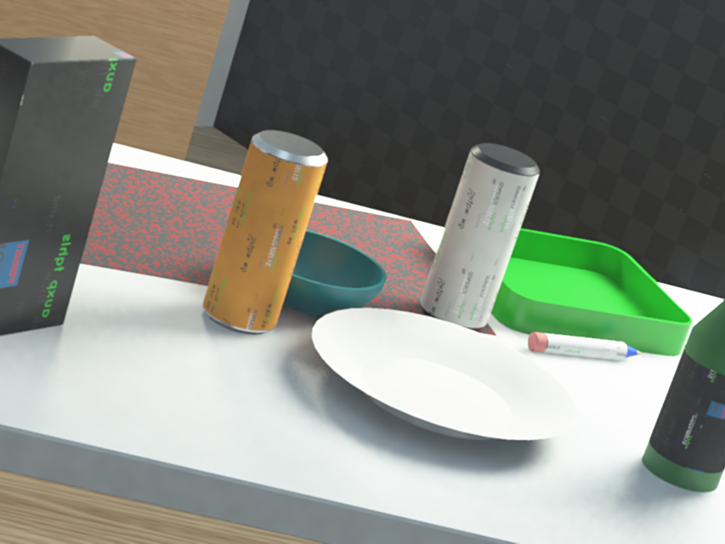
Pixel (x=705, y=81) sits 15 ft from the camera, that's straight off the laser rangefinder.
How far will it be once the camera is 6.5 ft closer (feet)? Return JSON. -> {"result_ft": 8.5}
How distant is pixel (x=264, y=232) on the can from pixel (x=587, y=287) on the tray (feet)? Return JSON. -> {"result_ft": 1.6}
